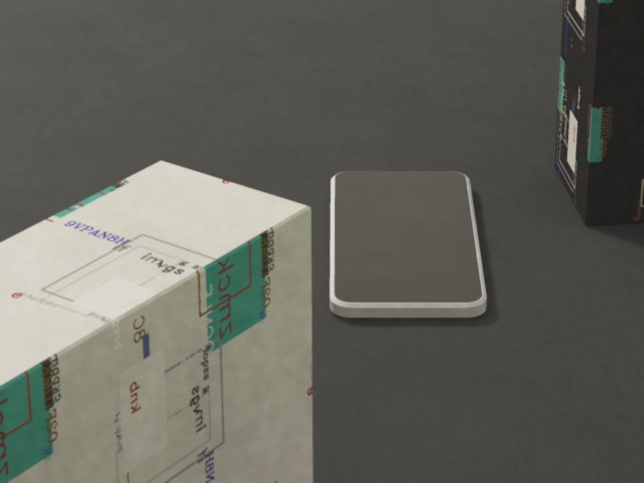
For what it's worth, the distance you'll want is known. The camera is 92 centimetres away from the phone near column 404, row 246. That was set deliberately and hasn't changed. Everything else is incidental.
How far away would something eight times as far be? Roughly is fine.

736 centimetres

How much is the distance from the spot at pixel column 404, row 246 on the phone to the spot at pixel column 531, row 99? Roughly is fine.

22 centimetres

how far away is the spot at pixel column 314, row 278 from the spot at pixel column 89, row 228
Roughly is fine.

32 centimetres

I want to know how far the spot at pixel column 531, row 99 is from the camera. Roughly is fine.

111 centimetres

